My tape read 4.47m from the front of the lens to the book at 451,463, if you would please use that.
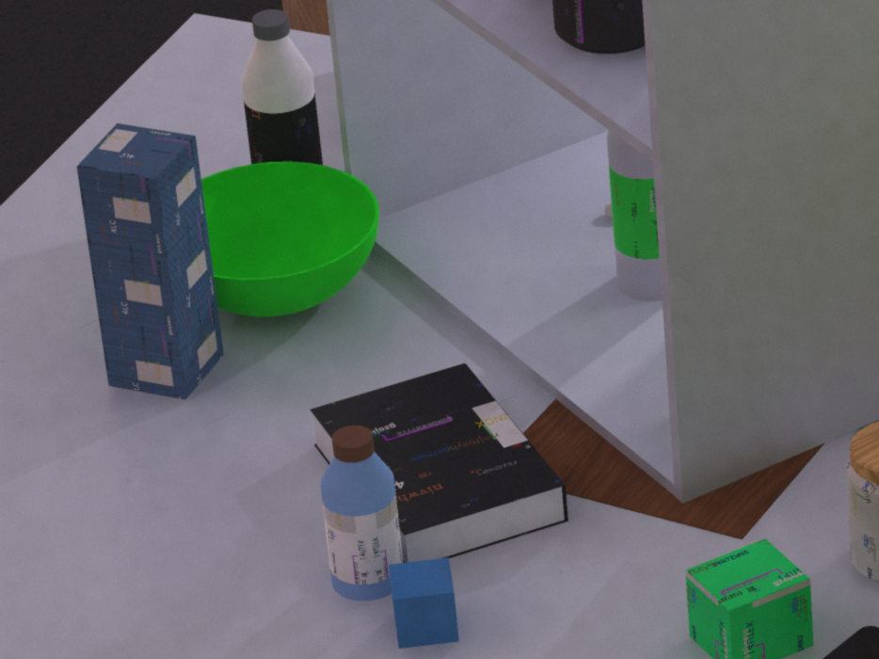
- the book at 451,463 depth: 4.47m.
